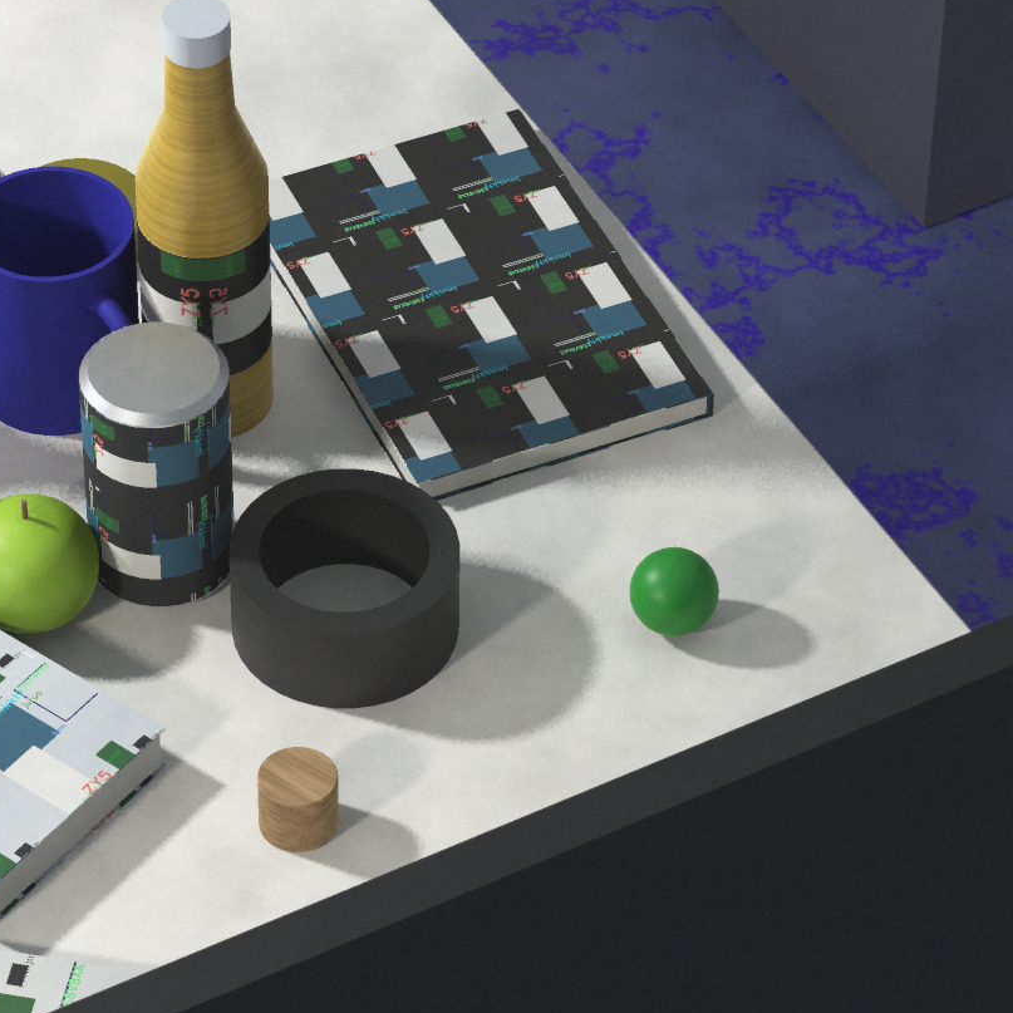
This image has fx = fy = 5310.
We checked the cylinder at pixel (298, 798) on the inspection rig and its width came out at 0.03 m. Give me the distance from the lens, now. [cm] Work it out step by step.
Physical span ≈ 3.0 cm (from the question)
Edge pixels: (259, 799), (338, 799)
Span in the image = 338 - 259 = 79 px
Distance = focal length · physical span / span in the image = 5310 · 3.0 / 79 = 201.6 cm
